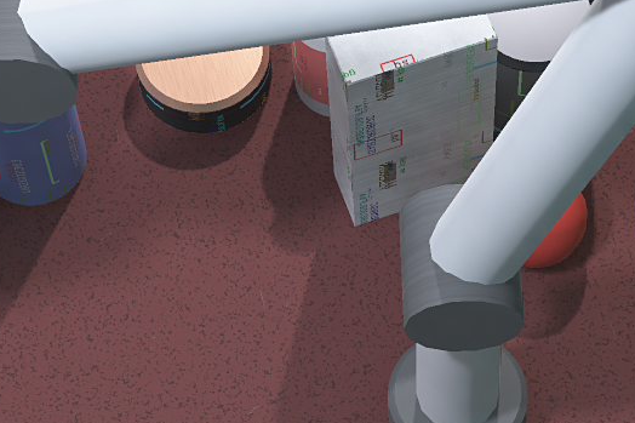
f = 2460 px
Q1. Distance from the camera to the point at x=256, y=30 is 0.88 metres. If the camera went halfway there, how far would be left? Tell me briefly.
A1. Going by the figure you gave, it's 0.44 metres.

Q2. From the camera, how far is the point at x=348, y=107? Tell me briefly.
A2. Depth: 1.095 metres.

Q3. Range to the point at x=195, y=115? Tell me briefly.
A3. 1.205 metres from the camera.

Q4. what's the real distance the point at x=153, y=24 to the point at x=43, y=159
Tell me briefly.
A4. Straight line: 0.283 metres.

